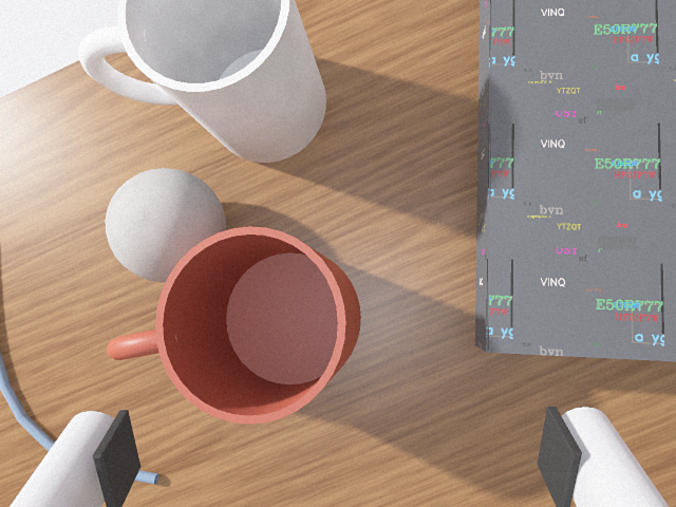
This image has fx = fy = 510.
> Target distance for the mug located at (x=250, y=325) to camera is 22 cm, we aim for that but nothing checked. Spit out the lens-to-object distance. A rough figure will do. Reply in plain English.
The distance between the lens and the mug located at (x=250, y=325) is 27 cm.
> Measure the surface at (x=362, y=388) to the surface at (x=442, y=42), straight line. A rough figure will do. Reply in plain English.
In the real scene, the surface at (x=362, y=388) and the surface at (x=442, y=42) are separated by 19 cm, point to point.
